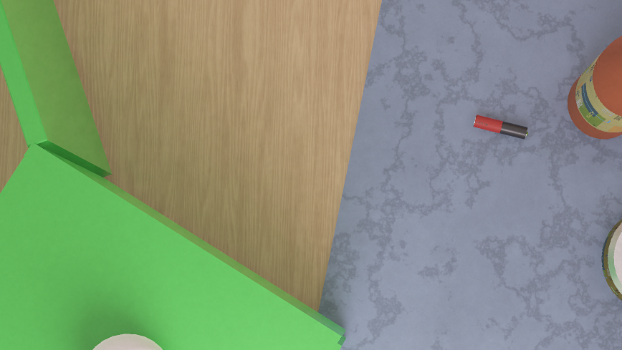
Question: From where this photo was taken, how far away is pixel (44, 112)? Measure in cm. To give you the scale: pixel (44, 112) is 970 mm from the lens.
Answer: 97 centimetres

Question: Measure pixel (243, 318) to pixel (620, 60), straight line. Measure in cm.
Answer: roughly 36.3 centimetres

